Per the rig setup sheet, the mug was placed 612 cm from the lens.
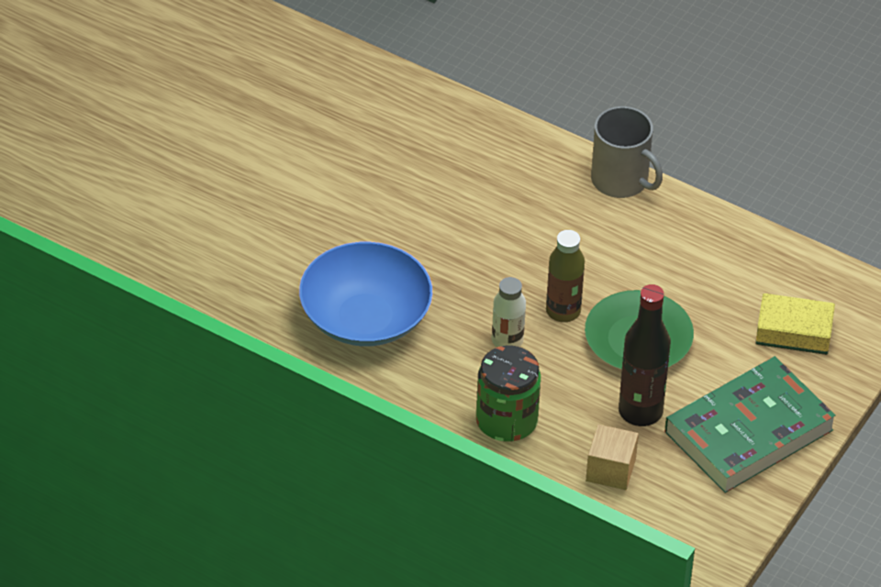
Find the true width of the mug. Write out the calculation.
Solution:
Distance from the camera = 612.0 cm, as given
Edges: (593, 152), (651, 152)
Span in the image = 651 - 593 = 58 px
Focal length: about 3790 px
Real span = distance from the camera * span in the image / focal length = 612.0 * 58 / 3790 = 9.4 cm
